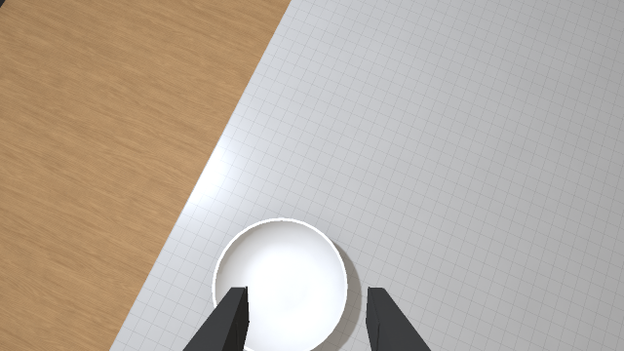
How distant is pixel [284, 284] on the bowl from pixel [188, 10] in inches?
58.6 inches
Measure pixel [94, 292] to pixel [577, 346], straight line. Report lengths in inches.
56.8 inches
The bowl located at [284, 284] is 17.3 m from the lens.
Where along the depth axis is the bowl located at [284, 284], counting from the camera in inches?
That 17.3 m doesn't fit this picture. I'd estimate 17.3 inches.
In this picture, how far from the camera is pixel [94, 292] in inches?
52.2 inches
